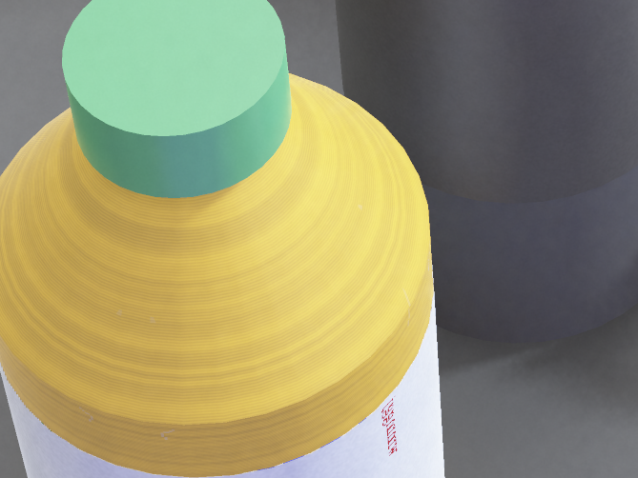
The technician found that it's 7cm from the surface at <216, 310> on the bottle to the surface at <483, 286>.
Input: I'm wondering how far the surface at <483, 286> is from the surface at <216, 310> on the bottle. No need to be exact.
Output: 7cm.
